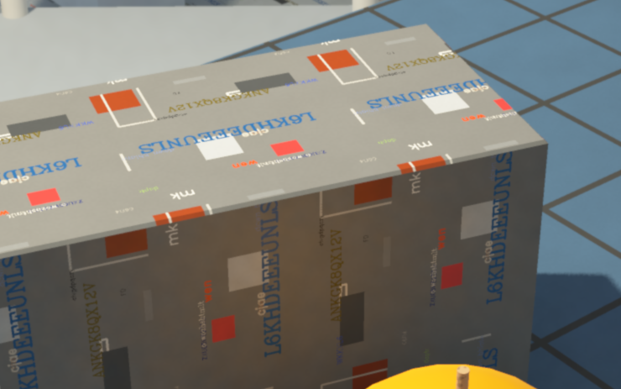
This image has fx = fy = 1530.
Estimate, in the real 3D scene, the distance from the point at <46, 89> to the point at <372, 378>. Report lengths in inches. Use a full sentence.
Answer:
The direct distance between the point at <46, 89> and the point at <372, 378> works out to 46 in.
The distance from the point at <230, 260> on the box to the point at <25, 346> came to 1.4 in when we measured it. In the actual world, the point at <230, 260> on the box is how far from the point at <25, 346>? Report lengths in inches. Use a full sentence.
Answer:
Taking depth into account, the point at <230, 260> on the box and the point at <25, 346> are 1.4 in apart.
